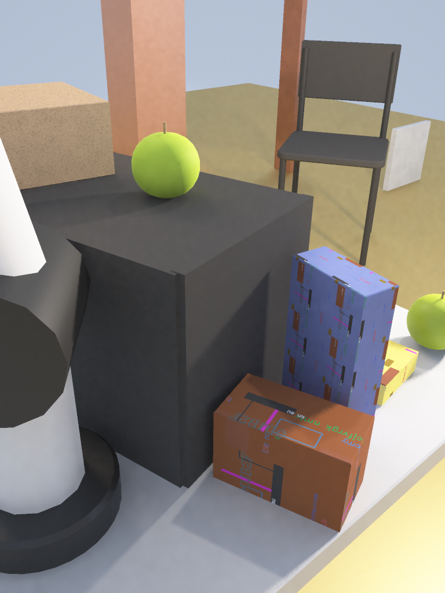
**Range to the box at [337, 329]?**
0.496 m.

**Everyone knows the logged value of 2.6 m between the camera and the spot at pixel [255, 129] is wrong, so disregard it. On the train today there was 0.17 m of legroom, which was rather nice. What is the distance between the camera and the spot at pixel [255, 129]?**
4.668 m.

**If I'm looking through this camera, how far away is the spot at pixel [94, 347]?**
0.494 m.

